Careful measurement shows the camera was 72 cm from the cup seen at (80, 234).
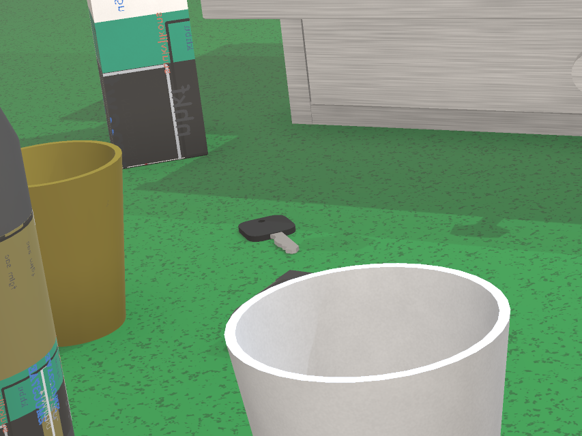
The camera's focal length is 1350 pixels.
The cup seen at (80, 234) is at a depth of 72 cm.
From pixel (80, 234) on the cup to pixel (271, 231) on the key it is 18 cm.
